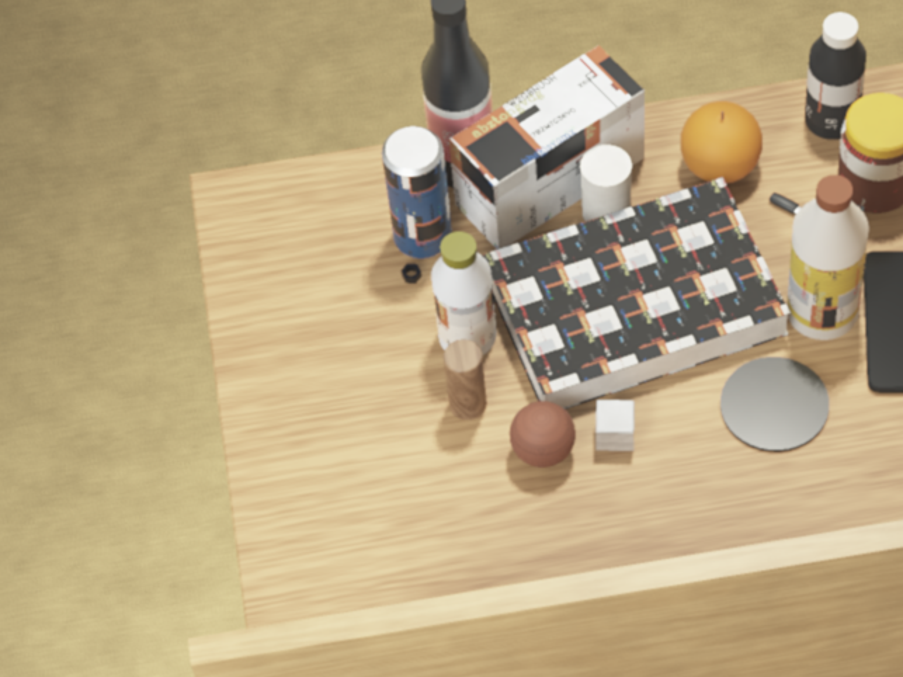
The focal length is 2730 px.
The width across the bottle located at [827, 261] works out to 0.06 metres.
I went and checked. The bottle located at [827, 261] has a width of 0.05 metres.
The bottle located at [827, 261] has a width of 0.05 metres.
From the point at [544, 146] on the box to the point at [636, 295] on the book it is 0.12 metres.
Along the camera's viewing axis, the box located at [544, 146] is 1.91 metres out.
